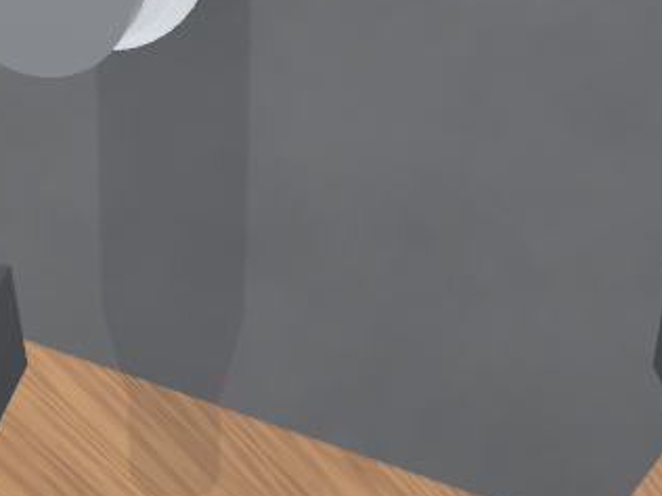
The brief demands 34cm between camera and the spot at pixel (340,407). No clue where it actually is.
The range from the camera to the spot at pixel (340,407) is 35cm.
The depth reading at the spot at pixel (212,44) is 28cm.
